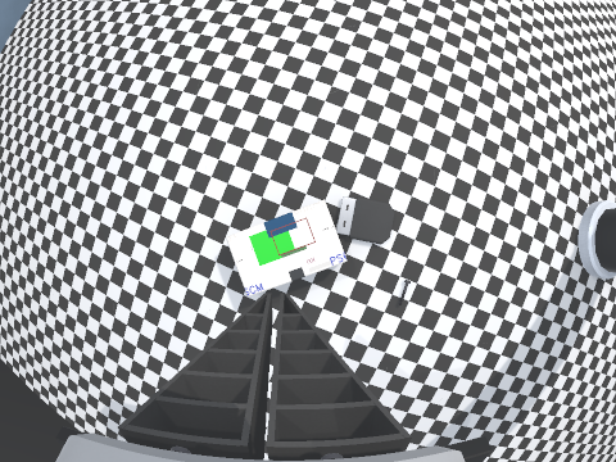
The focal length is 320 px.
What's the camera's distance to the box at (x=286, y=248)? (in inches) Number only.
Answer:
9.7
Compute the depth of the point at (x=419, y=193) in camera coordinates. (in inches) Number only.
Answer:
10.7
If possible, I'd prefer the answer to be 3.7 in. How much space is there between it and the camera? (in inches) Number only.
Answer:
10.7
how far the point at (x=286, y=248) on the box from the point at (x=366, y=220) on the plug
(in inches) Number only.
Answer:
2.9
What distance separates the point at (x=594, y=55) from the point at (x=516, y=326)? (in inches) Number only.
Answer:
15.3
